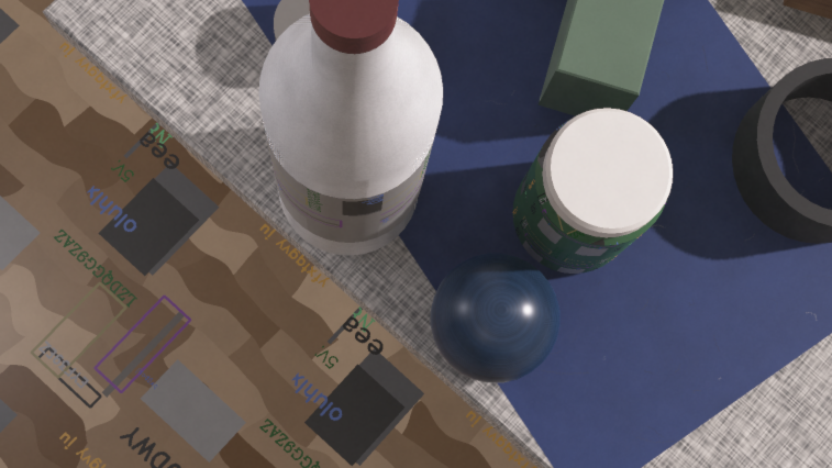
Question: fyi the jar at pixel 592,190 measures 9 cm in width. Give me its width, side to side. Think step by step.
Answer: True span = 9.0 cm (your figure)
So the width is 9.0 cm.
